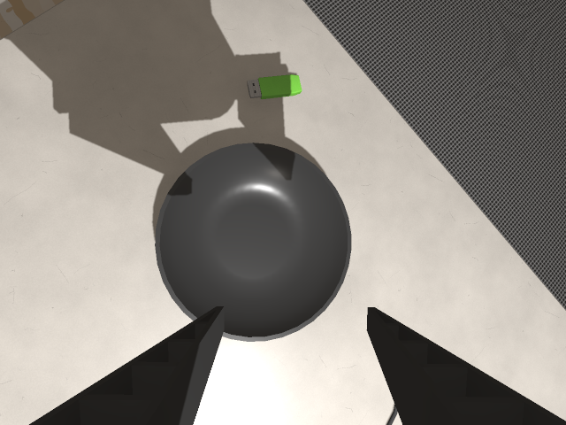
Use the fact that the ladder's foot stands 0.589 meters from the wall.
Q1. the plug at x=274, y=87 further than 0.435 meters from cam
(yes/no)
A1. no

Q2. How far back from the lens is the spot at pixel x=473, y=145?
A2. 1.381 meters

